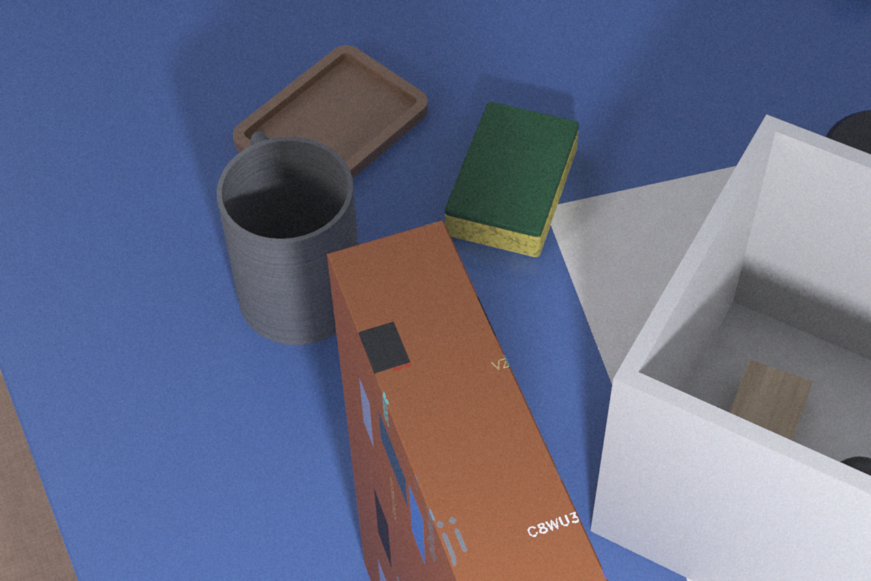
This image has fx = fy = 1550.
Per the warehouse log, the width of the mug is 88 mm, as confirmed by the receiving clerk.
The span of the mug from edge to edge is 88 mm.
